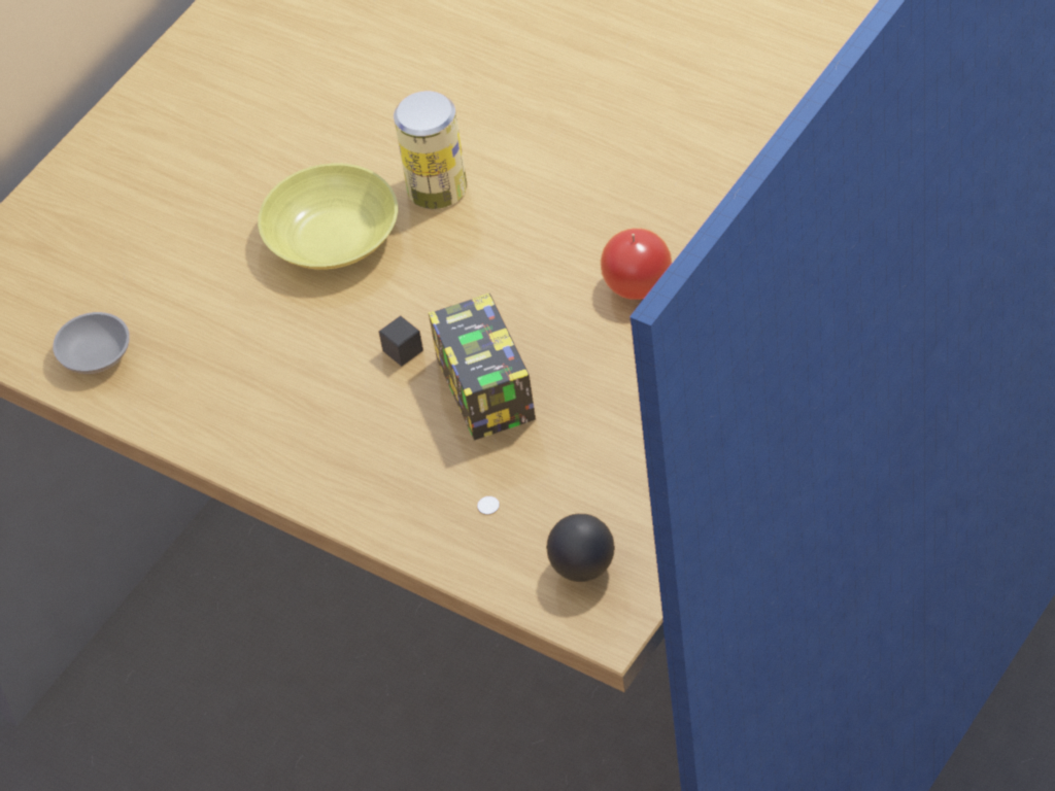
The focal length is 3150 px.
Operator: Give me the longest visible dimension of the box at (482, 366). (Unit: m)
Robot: Along its longest axis, the box at (482, 366) measures 0.14 m.
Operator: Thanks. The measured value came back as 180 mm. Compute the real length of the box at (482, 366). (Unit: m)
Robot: The true length of the box at (482, 366), not its pixel size, is 0.18 m.
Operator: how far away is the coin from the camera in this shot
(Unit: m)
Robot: The z-distance from the camera to the coin is 4.08 m.
